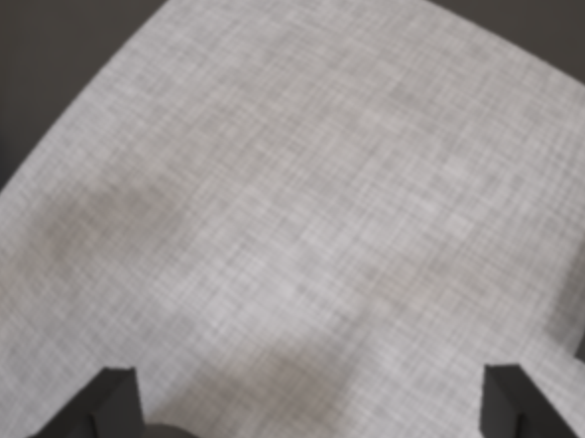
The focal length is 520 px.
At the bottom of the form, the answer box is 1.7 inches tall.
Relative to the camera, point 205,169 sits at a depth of 11 inches.
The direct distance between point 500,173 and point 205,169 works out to 6.2 inches.
